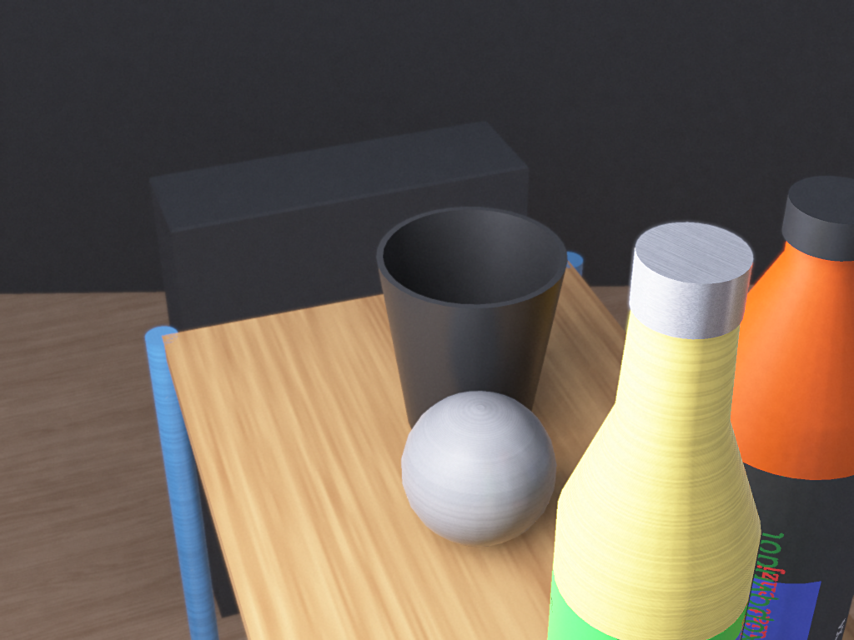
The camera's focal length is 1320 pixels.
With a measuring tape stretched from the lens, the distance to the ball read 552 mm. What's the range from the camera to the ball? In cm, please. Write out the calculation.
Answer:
Depth = 55.2 cm (given)
No estimate is needed, so the answer is 55.2 cm.
